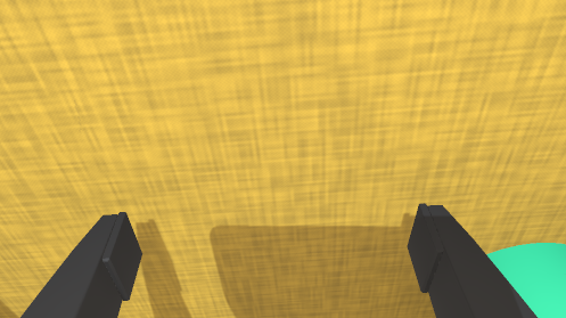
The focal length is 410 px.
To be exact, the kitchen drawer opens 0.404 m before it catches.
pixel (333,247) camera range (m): 0.136
